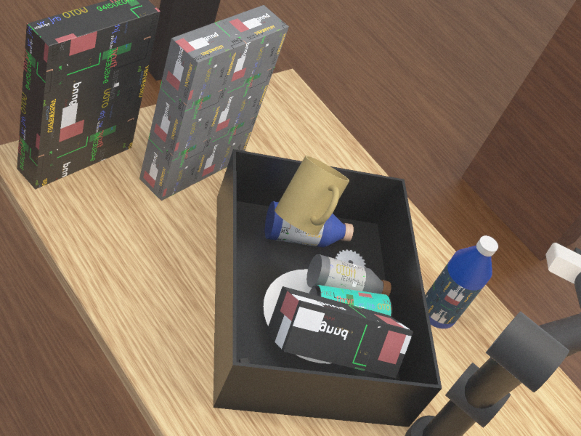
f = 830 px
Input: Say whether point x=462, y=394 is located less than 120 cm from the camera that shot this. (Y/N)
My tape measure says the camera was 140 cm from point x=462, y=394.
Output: N
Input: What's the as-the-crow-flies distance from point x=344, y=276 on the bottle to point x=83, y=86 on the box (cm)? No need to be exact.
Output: 63 cm
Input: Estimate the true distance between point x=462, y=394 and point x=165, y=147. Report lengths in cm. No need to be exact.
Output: 76 cm
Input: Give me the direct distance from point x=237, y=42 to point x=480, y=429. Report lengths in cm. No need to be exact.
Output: 89 cm
